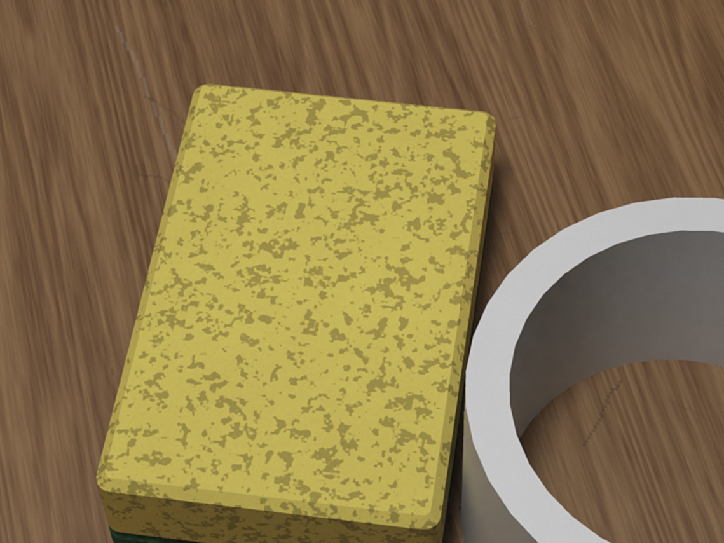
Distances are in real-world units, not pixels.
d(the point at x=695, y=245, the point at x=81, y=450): 14 cm
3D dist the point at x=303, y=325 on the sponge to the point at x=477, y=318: 5 cm
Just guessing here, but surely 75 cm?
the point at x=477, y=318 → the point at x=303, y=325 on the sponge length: 5 cm
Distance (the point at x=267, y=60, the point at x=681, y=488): 15 cm
